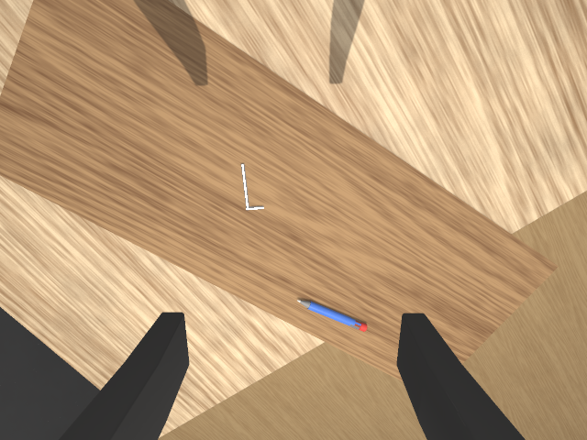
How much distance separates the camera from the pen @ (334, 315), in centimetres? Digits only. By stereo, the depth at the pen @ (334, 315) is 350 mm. 35
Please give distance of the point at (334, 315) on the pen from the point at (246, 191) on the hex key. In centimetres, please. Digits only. 14.8
